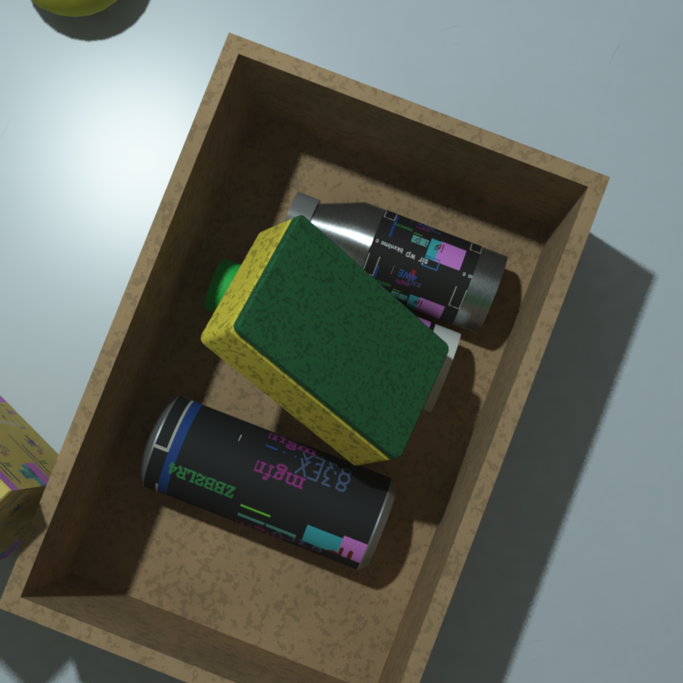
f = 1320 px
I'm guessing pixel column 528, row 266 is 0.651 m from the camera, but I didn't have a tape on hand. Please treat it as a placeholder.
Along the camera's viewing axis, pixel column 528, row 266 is 0.757 m out.
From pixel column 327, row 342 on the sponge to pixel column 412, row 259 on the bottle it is 0.101 m.
